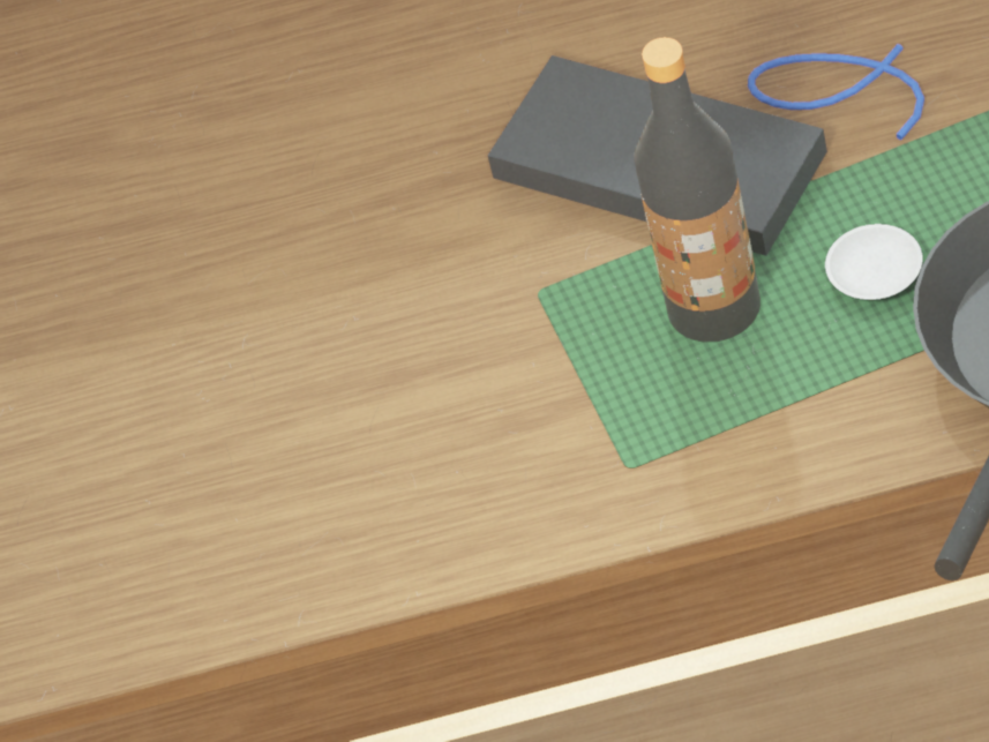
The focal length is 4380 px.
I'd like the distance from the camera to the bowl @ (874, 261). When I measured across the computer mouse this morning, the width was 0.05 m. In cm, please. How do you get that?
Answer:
True size ~ 7.6 cm
Edge pixels: (826, 261), (921, 261)
Size in the image = 921 - 826 = 95 px
Distance = focal length * true size / size in the image = 4380 * 7.6 / 95 = 350.4 cm
